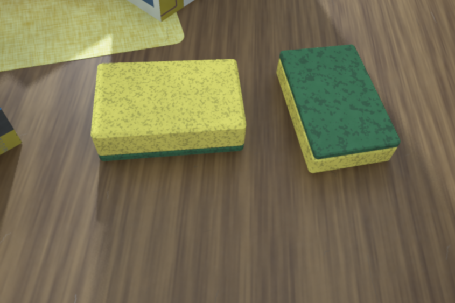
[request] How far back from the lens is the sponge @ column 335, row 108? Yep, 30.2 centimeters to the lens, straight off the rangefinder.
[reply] 30.2 centimeters.
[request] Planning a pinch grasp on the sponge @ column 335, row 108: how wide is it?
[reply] 6.5 centimeters wide.
